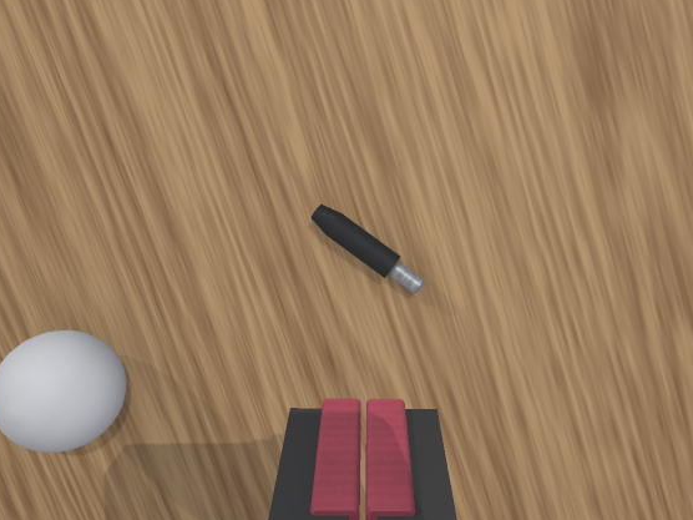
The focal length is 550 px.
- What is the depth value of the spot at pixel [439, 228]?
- Somewhere near 17.3 cm.
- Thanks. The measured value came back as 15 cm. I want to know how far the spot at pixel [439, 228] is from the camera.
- From what you told me, 15 cm.
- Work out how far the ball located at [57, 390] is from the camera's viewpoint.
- It's 14.5 cm away.
